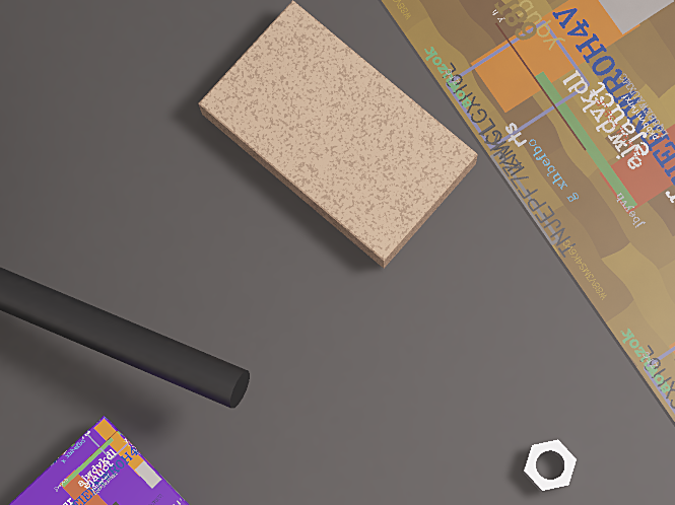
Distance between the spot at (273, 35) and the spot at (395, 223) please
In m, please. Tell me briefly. Looks like 0.13 metres.
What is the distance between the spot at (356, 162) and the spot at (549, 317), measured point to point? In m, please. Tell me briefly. Approximately 0.141 metres.
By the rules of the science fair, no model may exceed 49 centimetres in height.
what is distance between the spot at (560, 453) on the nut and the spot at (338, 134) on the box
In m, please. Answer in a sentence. I'd say 0.219 metres.
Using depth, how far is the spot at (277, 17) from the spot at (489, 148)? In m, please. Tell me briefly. ~0.676 metres
